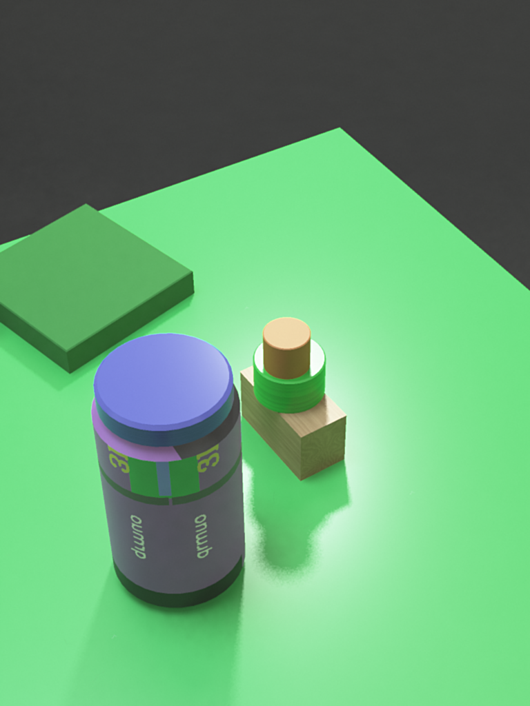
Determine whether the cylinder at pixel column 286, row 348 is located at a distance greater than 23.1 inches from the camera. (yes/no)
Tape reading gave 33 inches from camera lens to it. yes
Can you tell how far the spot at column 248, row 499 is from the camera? It's 34.6 inches away.
